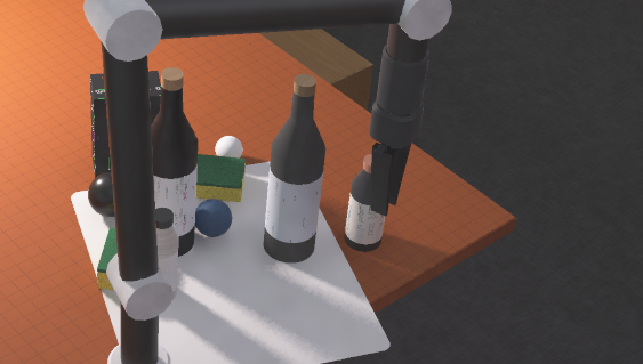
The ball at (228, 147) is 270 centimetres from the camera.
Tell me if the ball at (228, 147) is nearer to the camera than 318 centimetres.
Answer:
Yes
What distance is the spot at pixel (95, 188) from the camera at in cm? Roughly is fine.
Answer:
254 centimetres from the camera.
